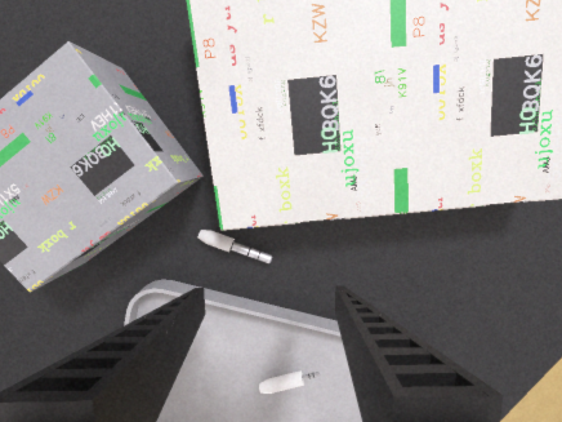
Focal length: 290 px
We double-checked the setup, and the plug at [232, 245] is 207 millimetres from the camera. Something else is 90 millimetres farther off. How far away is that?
It works out to 297 millimetres.
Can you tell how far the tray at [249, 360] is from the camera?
Depth: 230 millimetres.
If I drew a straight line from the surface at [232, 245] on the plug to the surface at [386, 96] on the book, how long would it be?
134 millimetres
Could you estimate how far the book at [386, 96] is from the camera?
159 millimetres from the camera.
